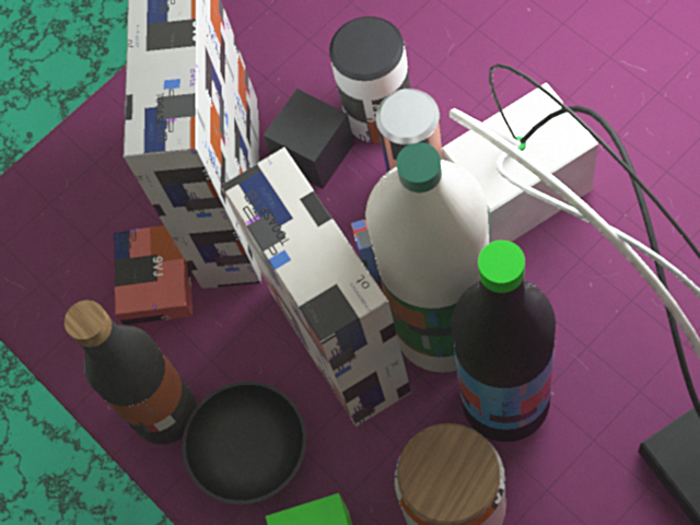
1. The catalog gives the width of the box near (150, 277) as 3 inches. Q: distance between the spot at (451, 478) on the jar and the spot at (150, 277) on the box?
16 inches
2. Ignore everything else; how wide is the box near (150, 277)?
3 inches
